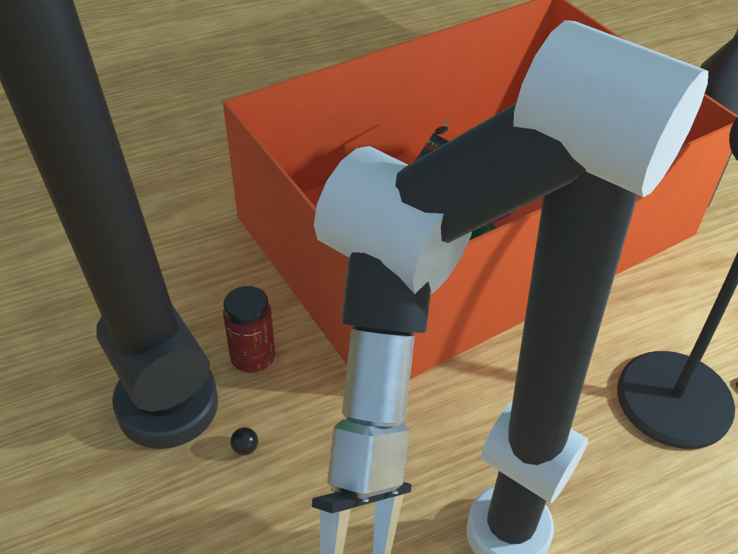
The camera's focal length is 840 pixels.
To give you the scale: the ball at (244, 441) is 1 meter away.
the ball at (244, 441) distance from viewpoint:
1 meter.
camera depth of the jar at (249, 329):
1.035 meters.
